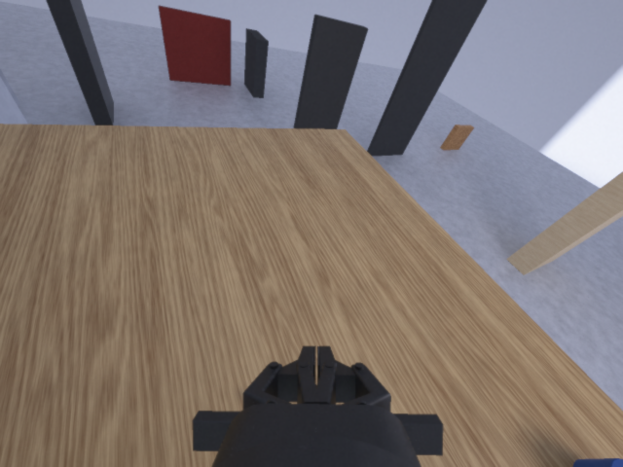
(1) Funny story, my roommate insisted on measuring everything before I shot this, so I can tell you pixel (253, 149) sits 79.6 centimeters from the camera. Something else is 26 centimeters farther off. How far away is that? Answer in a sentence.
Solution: That would be 105.6 centimeters.
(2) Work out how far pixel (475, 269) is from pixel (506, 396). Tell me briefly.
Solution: 29.7 centimeters
